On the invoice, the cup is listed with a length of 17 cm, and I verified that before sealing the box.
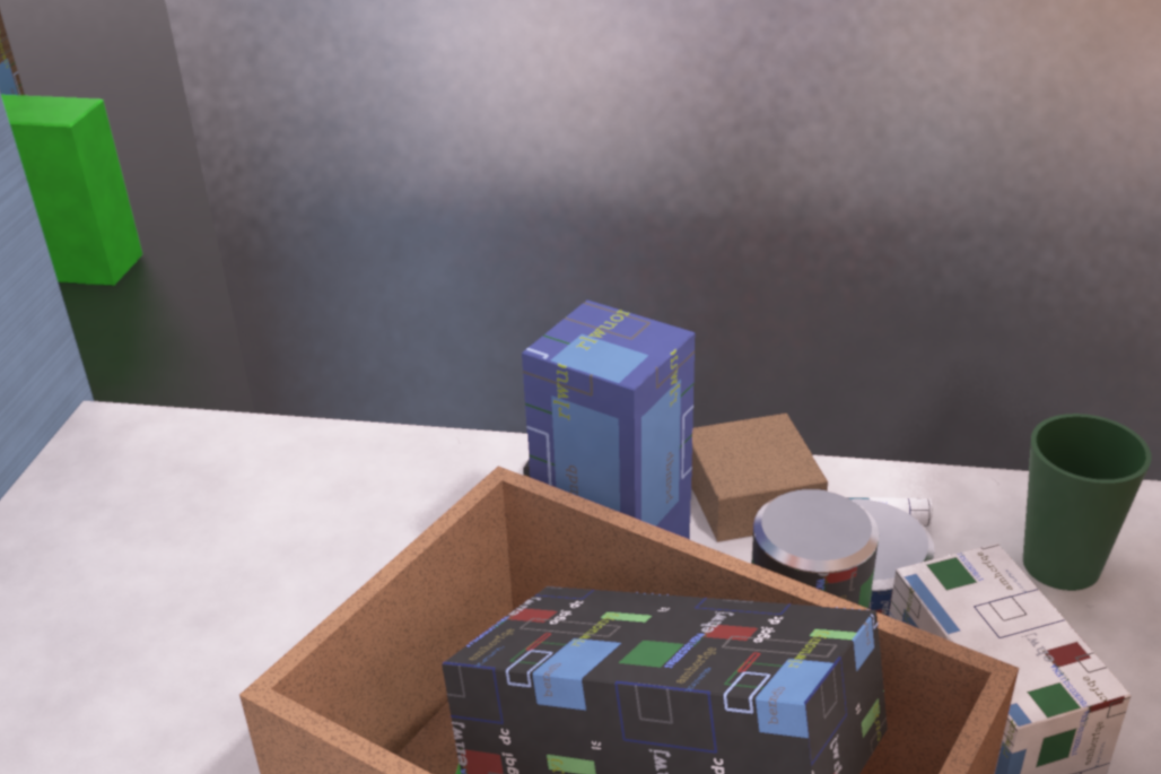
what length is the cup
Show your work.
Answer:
Physical size ≈ 17.0 cm (given)
No estimate is needed, so the answer is 17.0 cm.
